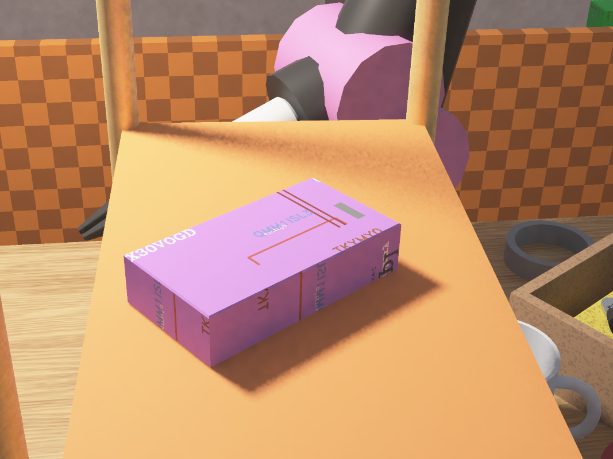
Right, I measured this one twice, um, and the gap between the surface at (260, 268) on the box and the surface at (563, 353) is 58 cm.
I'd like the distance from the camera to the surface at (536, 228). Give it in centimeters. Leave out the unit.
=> 130.6
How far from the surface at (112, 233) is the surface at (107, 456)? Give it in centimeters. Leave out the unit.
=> 20.9
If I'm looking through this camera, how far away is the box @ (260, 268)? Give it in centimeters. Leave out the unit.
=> 53.3
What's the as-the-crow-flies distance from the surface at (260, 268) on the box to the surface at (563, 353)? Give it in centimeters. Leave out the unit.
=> 58
